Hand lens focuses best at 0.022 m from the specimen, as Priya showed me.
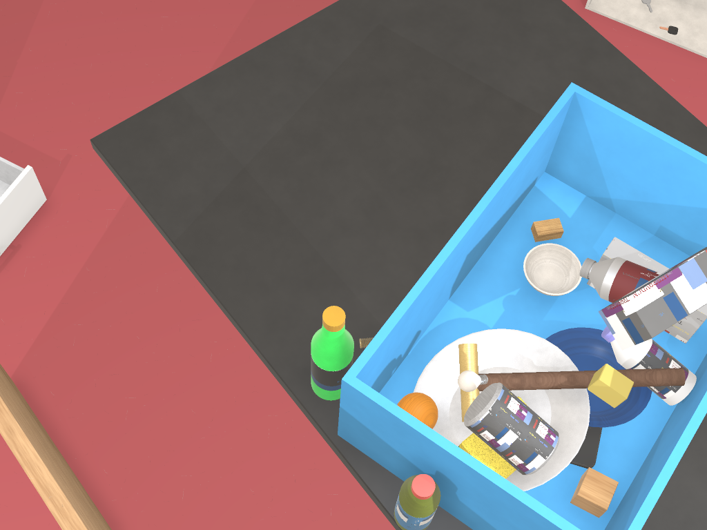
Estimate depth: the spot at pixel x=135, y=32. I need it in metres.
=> Around 2.6 m
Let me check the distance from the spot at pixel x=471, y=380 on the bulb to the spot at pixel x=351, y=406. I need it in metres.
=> Around 0.17 m
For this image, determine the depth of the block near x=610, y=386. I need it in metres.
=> Around 1.32 m
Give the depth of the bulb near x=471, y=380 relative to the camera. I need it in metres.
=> Around 1.34 m
